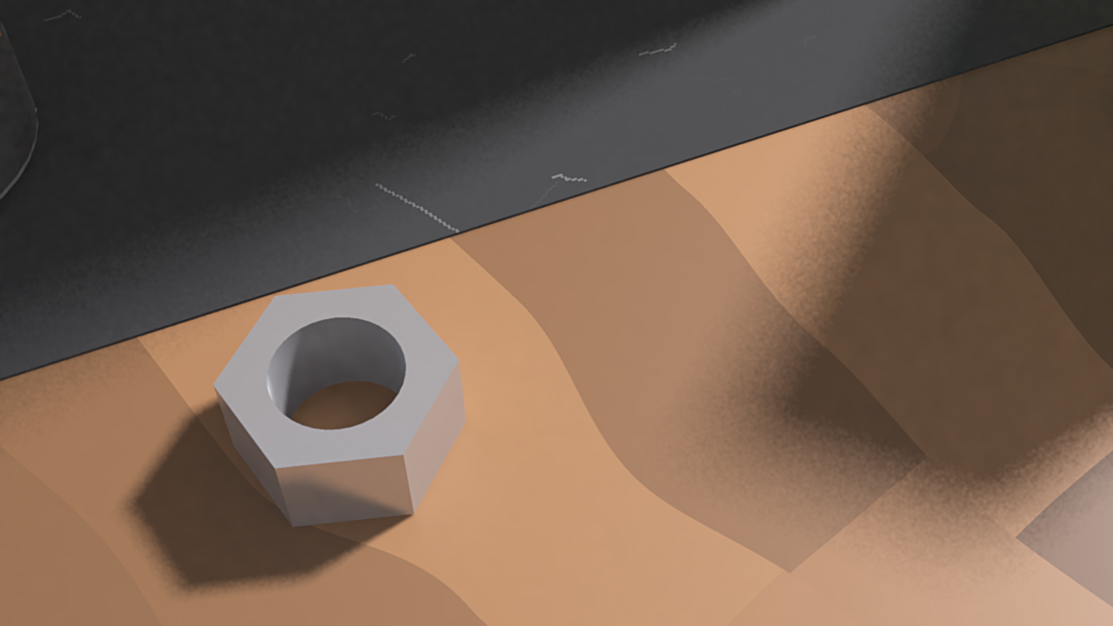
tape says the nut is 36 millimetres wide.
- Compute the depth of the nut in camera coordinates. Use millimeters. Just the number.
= 240
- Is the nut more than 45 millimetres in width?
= No
